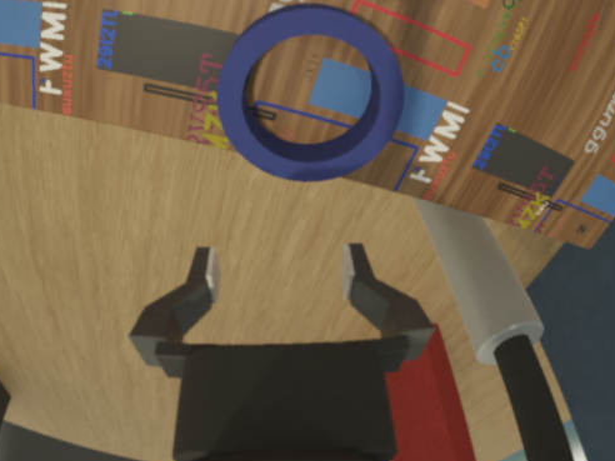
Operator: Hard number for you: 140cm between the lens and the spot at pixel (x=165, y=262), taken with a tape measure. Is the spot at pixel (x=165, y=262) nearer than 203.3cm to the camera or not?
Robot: yes
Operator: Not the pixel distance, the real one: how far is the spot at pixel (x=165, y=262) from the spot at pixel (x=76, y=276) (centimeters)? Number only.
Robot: 45.2
